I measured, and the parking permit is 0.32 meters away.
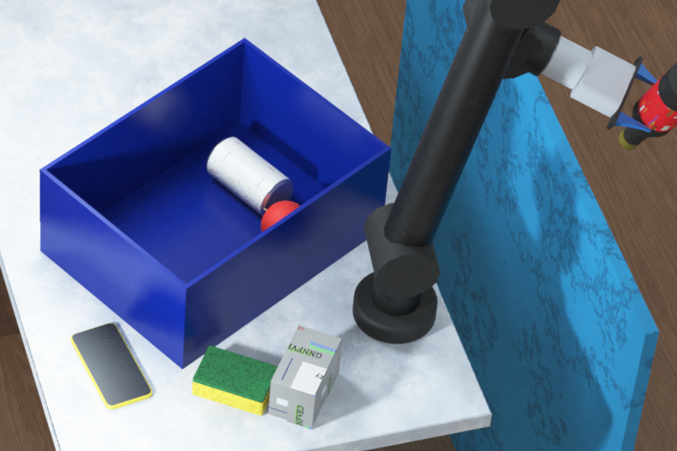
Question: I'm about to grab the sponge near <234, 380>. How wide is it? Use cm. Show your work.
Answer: Distance from the camera ≈ 436.7 cm
Edges: (226, 404), (241, 355)
Apparent size = √((241 − 226)² + (404 − 355)²) = 51 px
Focal length ≈ 3160 px
Actual size = distance from the camera × apparent size ÷ focal length = 436.7 × 51 ÷ 3160 = 7.0 cm
